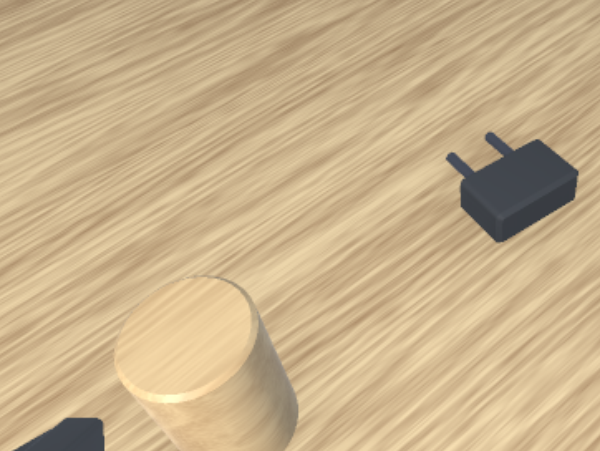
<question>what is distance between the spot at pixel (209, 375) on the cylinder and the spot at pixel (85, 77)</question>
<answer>Approximately 23.8 cm</answer>
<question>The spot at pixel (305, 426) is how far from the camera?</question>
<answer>Approximately 21.1 cm</answer>
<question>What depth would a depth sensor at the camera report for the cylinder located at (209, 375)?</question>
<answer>Approximately 16.8 cm</answer>
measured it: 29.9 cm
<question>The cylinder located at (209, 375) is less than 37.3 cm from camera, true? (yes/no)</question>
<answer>Yes</answer>
